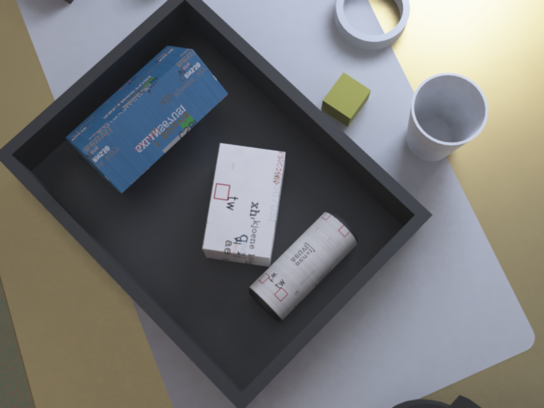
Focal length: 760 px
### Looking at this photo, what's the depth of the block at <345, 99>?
about 93cm

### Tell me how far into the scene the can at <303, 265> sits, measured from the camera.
about 86cm

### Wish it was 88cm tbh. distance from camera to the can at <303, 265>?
about 86cm

